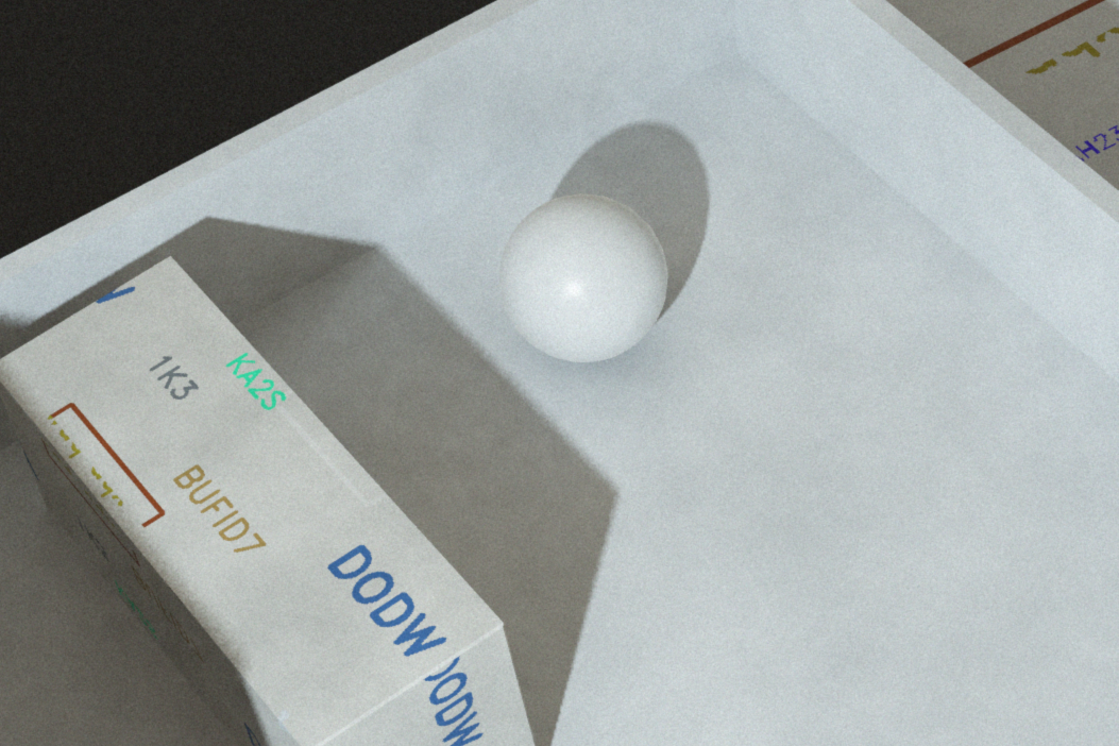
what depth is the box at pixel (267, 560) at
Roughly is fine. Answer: 108 cm
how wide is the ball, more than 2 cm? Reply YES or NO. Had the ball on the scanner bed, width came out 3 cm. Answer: YES
